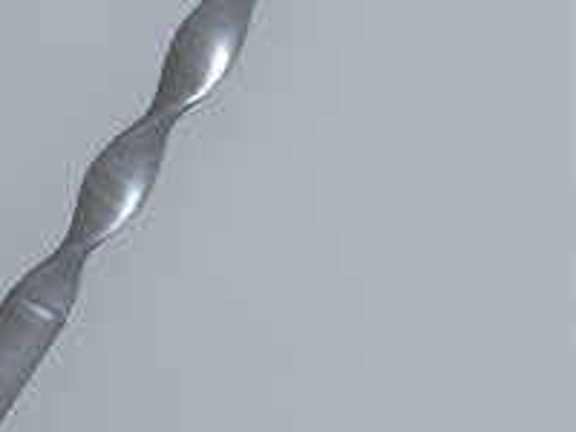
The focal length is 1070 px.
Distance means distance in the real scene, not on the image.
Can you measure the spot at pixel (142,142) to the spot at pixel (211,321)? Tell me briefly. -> They're about 24 millimeters apart.
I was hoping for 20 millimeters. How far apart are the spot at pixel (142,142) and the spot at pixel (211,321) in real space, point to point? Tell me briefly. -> Looks like 24 millimeters.
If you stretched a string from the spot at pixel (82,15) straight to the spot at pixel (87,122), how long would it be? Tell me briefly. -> Around 12 millimeters, point to point.
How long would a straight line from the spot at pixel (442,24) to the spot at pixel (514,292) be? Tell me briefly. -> It comes to 34 millimeters.
